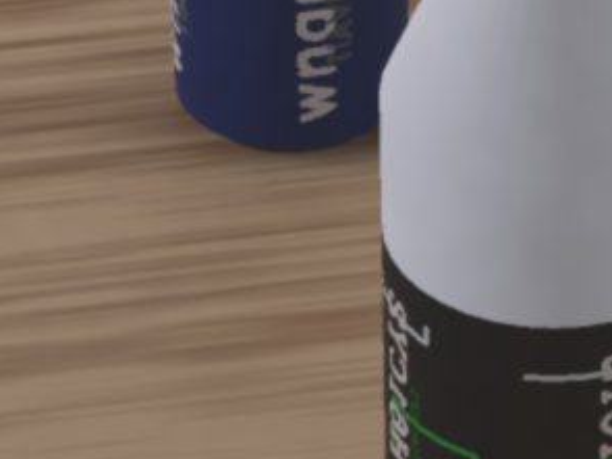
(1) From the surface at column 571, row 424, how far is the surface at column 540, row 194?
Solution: 0.064 m
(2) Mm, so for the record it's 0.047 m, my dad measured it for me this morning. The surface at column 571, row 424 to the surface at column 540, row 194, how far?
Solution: 0.047 m
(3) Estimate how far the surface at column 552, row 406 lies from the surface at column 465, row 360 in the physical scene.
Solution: 0.016 m
